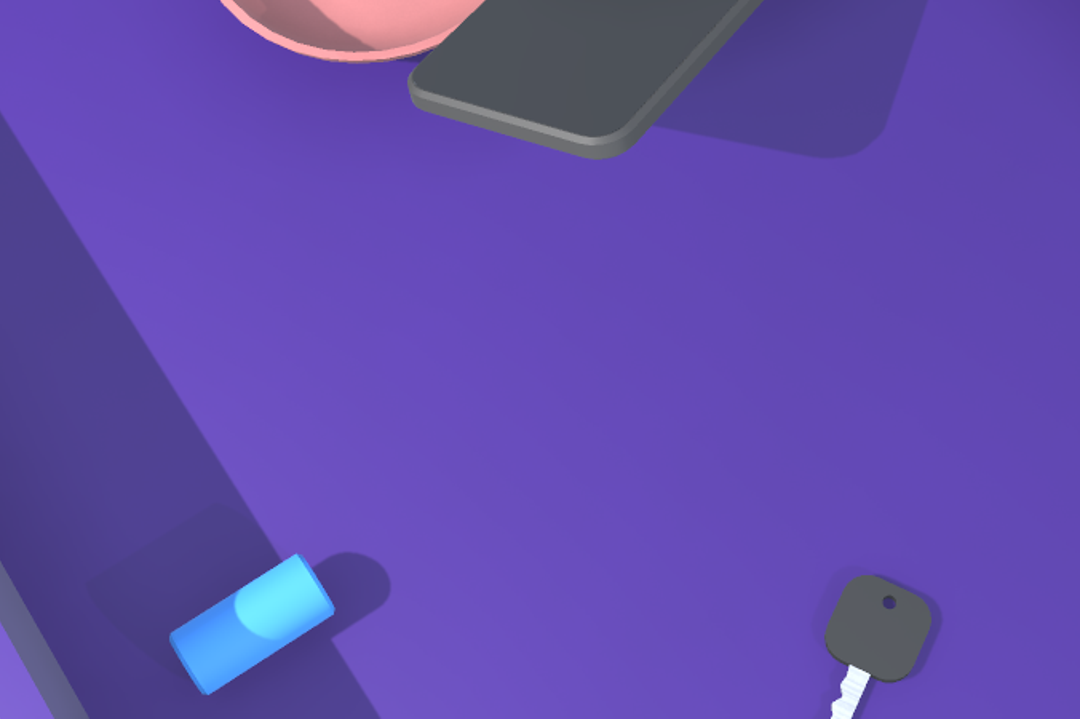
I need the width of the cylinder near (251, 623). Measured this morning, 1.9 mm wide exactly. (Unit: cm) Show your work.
1.9 mm can't be right, so I'll go by the picture.
Depth ≈ 55.5 cm
Opposite edges: (233, 595), (271, 654)
Size in the image = √((271 - 233)² + (654 - 595)²) = 70 px
Focal length ≈ 2040 px
Real size = depth × size in the image / focal length = 55.5 × 70 / 2040 = 1.9 cm
